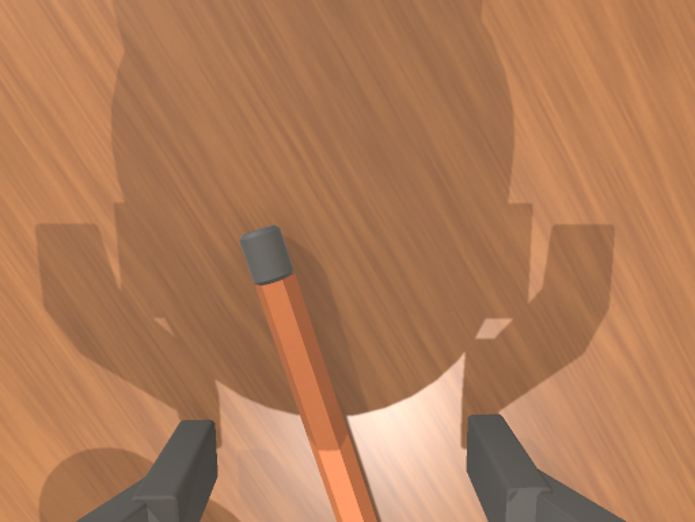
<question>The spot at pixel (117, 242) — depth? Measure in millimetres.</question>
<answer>136</answer>
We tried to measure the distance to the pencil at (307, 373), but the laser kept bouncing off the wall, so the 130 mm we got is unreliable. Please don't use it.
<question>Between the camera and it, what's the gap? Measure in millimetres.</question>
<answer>132</answer>
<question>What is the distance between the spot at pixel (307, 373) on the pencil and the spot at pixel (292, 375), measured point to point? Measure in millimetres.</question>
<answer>4</answer>
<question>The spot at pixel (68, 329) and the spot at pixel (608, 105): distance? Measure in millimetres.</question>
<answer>151</answer>
